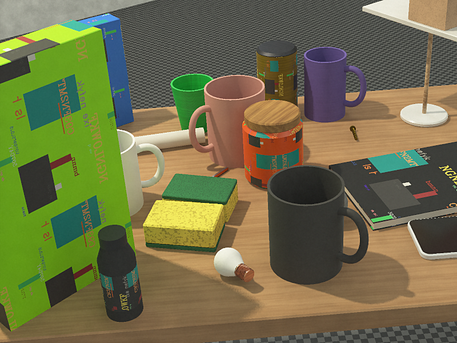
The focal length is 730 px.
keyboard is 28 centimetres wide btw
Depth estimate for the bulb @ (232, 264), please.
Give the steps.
True span ~ 2.9 cm
Opposite edges: (224, 276), (241, 258)
Span in pixels = sqrt((241 - 224)**2 + (276 - 258)**2) = 25 px
Distance = focal length * true span / span in pixels = 730 * 2.9 / 25 = 84.7 cm
